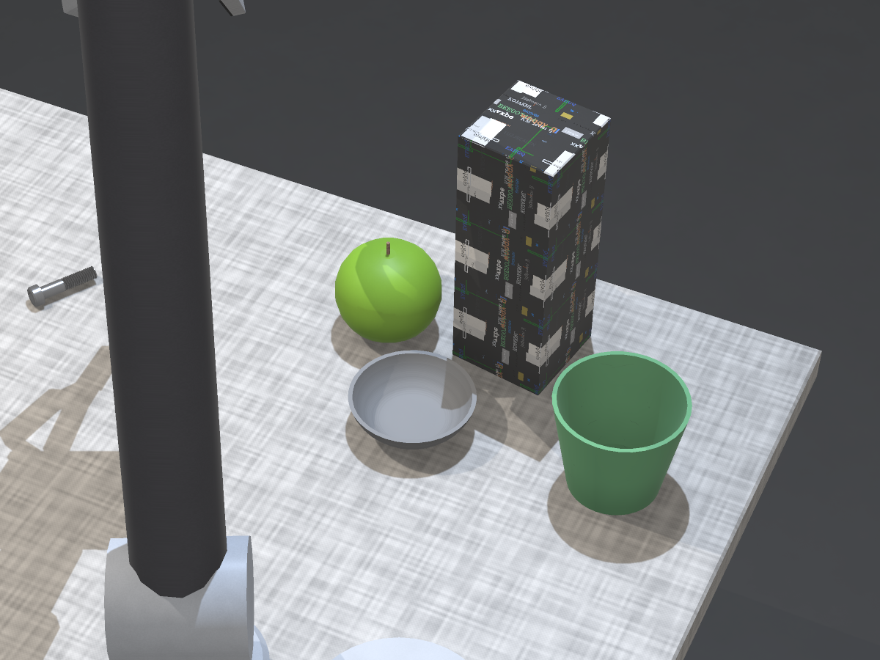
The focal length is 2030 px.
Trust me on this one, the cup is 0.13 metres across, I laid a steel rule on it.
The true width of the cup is 0.13 metres.
